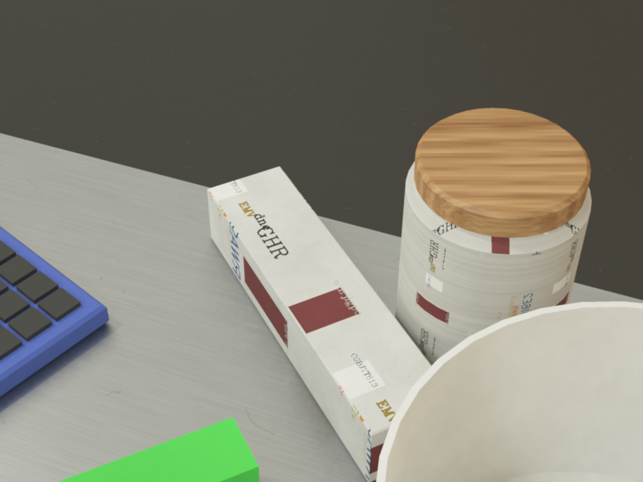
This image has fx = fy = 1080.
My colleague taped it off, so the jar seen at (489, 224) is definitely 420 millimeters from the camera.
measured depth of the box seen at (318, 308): 483 millimeters
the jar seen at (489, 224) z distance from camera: 420 millimeters
